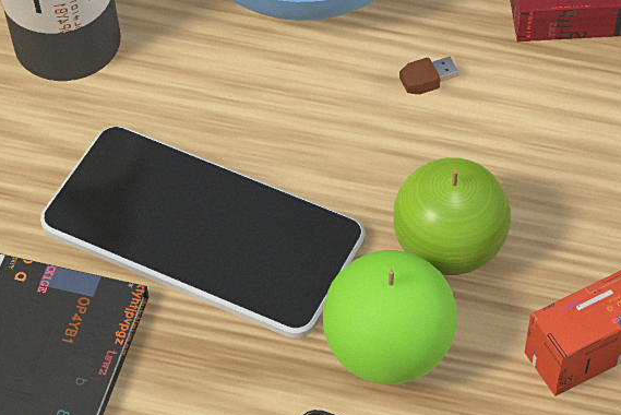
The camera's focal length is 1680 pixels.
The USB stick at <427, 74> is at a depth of 92.3 cm.
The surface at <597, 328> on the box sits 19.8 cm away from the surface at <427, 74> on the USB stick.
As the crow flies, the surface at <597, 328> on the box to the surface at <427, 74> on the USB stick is 19.8 cm.
